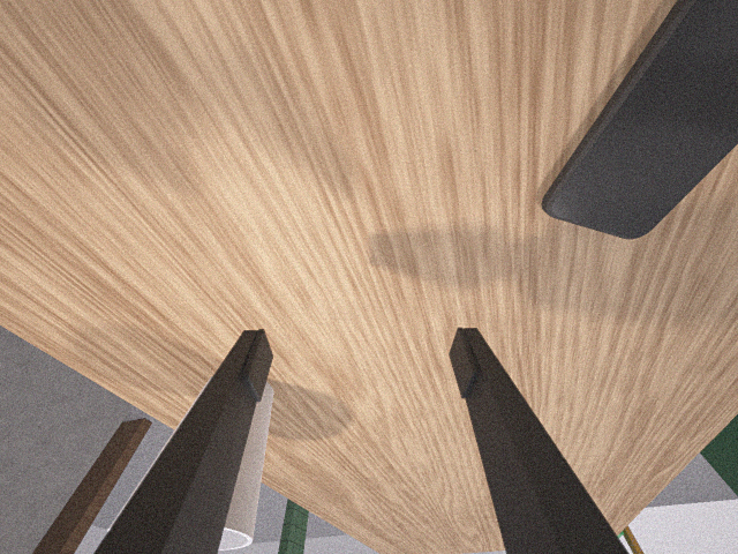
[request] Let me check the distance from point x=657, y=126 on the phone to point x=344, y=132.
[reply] 5.7 inches
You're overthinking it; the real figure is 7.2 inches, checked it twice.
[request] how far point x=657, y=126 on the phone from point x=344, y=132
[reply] 7.2 inches
